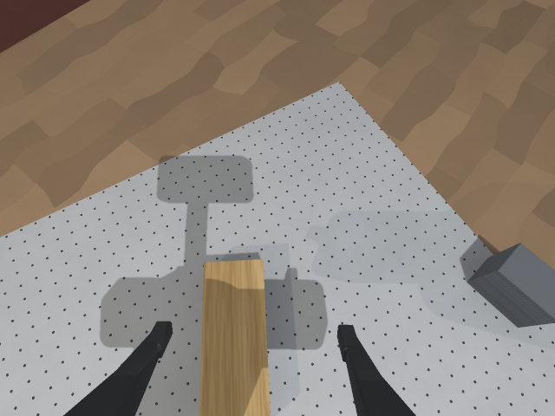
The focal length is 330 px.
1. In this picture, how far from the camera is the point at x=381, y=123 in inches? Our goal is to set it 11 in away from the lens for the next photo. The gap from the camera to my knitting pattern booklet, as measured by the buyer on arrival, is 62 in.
About 13.4 in.
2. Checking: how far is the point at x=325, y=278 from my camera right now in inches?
About 10.6 in.
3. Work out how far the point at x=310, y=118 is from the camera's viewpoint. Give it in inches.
About 13.3 in.
